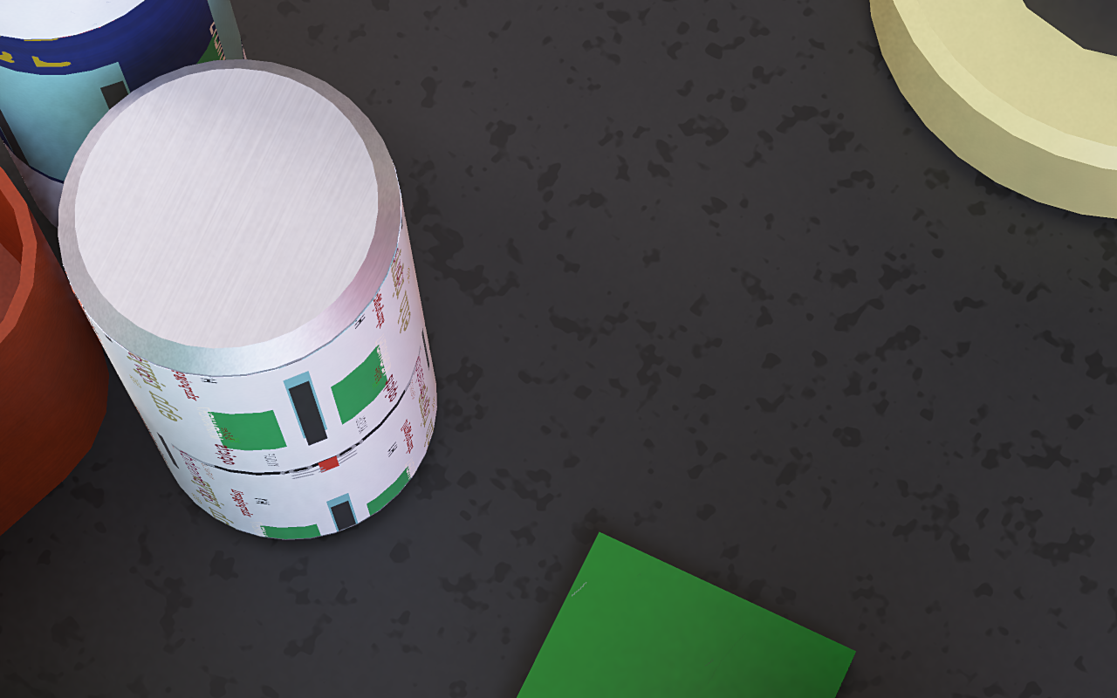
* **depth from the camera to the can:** 0.476 m
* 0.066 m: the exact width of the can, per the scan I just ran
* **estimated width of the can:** 0.066 m
